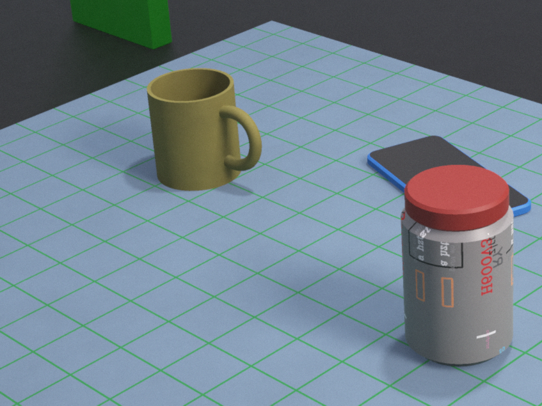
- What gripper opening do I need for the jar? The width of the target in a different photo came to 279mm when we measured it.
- around 68mm
